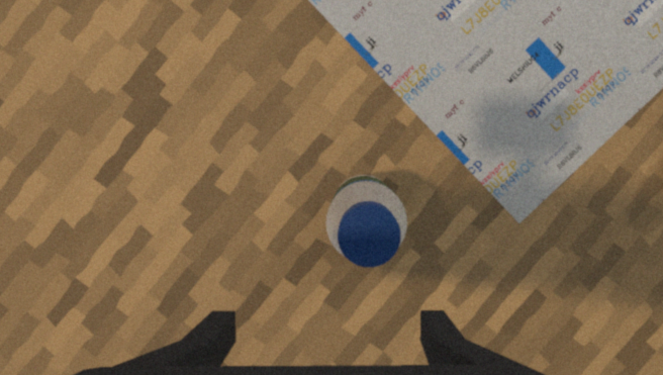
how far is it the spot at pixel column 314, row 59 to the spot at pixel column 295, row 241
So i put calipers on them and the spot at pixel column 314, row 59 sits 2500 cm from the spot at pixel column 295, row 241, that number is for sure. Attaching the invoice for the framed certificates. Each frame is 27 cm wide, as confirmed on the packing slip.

About 13.8 cm, going by the photo. Is 2500 cm a typo?

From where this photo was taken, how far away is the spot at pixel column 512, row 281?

27.2 cm.

